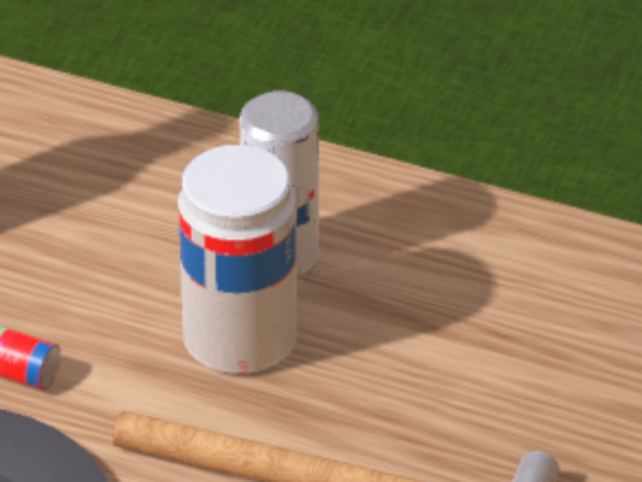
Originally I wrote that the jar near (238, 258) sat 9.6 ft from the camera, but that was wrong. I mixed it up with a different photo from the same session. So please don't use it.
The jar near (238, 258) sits 10.4 ft from the camera.
